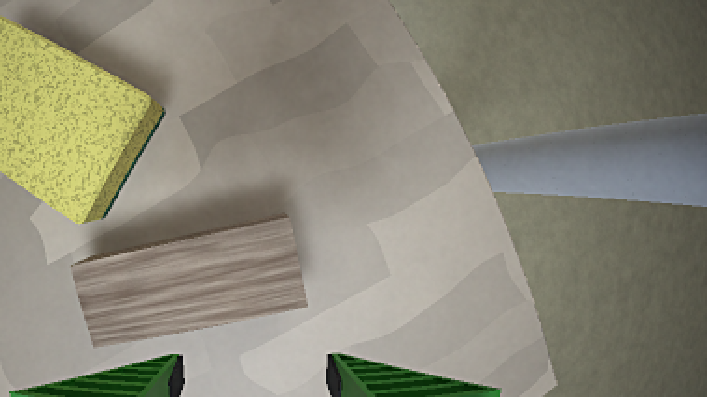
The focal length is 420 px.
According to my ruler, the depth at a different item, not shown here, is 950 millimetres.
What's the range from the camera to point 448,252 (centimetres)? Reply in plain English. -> About 24.8 cm.
